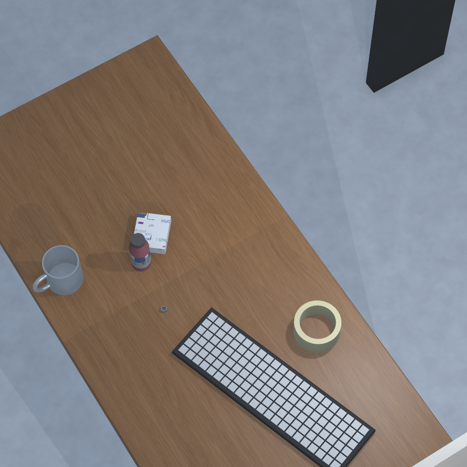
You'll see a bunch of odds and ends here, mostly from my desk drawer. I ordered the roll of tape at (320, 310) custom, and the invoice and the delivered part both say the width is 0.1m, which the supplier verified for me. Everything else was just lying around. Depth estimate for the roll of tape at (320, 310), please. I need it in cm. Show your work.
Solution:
Actual size ≈ 10.0 cm, as given
Endpoints: (293, 324), (340, 328)
Size in pixels = √((340 - 293)² + (328 - 324)²) = 47 px
Focal length ≈ 1420 px
Depth = focal length · actual size / size in pixels = 1420 · 10.0 / 47 = 302.1 cm
